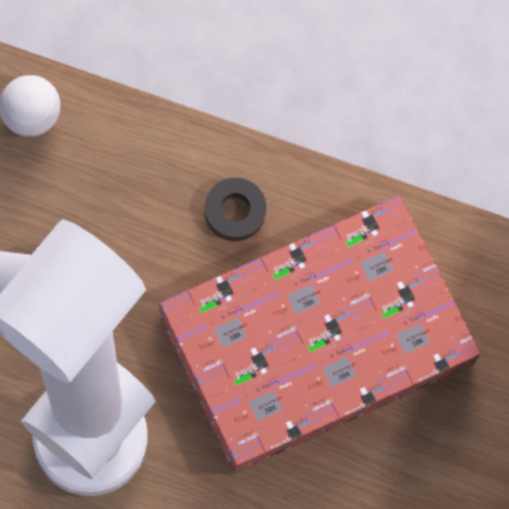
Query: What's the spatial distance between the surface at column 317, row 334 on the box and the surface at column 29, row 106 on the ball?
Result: 0.39 m.
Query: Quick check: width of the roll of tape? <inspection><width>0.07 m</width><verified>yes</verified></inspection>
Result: 0.07 m.
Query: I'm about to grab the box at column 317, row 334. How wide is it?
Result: 0.21 m.
